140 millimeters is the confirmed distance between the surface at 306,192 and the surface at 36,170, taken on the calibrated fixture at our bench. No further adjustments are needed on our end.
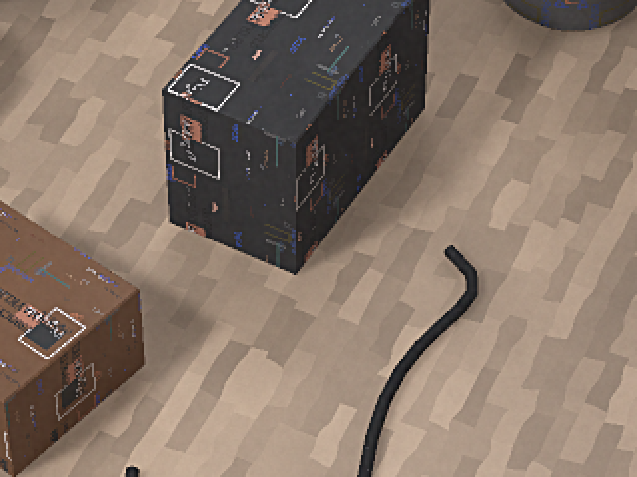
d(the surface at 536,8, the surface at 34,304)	308 millimeters
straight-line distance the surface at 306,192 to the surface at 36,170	140 millimeters
